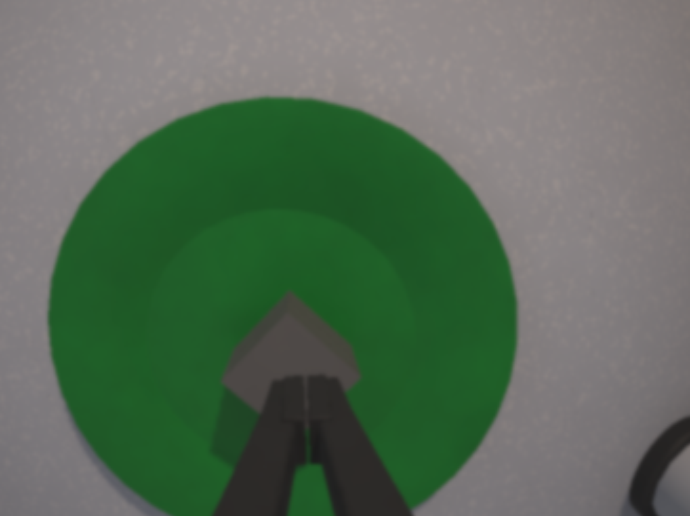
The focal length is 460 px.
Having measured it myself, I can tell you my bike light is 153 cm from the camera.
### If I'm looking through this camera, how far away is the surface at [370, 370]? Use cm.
23.1

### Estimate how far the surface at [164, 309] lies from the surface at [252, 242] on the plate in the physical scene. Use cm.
5.7

